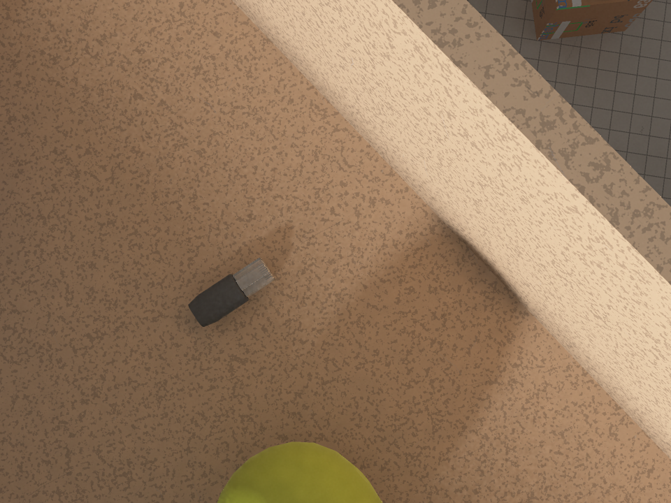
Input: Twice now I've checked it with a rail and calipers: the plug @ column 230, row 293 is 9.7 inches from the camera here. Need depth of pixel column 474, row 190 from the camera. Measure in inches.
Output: 7.6
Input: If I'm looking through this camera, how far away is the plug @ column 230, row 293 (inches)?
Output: 9.7
